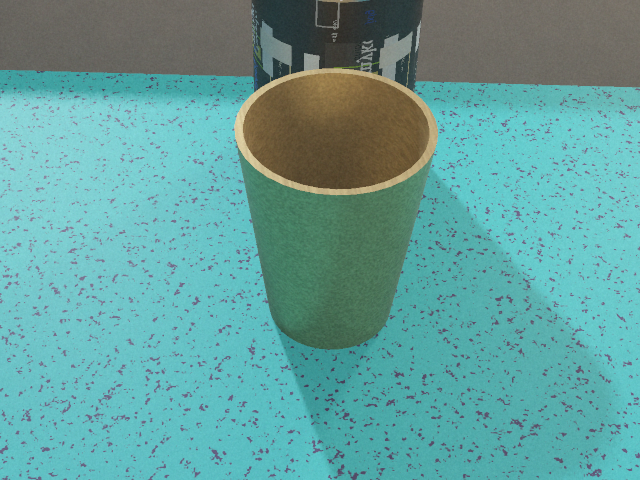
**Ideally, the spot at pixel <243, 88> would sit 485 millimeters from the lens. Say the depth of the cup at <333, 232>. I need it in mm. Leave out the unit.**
368

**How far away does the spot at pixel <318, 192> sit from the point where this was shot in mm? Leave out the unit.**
354

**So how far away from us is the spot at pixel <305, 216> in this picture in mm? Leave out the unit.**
364

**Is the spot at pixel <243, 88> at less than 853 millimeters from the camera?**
Yes.

